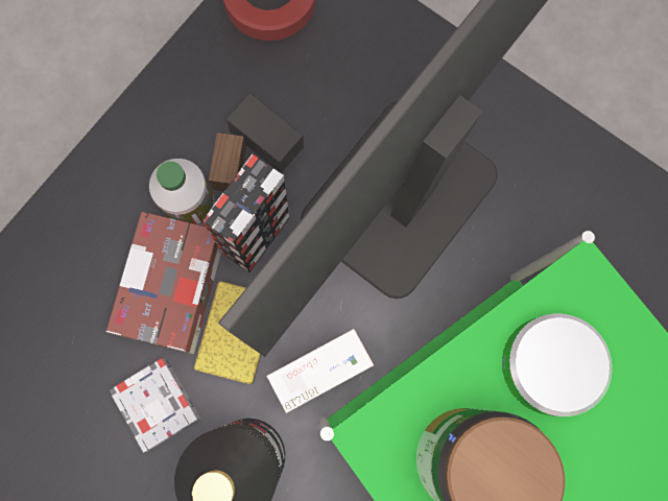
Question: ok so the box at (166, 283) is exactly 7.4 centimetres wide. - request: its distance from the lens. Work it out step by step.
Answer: Real size = 7.4 cm (as stated)
Opposite edges: (124, 271), (209, 293)
Apparent size = sqrt((209 - 124)^2 + (293 - 271)^2) = 88 px
Focal length ≈ 710 px
Depth = focal length * real size / apparent size = 710 * 7.4 / 88 = 59.7 cm
